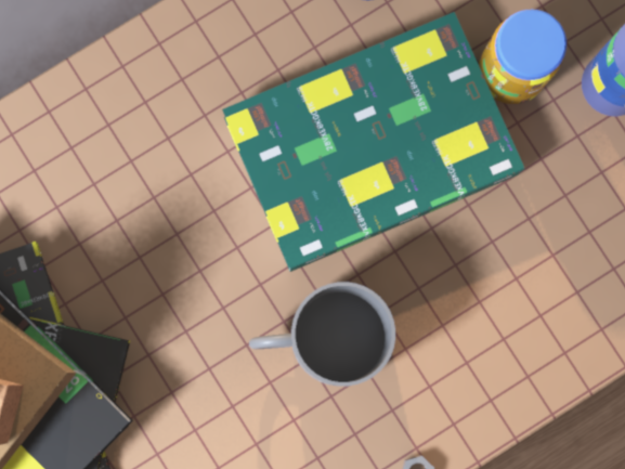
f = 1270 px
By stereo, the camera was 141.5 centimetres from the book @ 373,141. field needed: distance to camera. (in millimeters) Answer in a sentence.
The range from the camera to the book @ 373,141 is 1415 millimeters.
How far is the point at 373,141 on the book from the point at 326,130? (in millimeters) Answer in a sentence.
As the crow flies, the point at 373,141 on the book to the point at 326,130 is 53 millimeters.
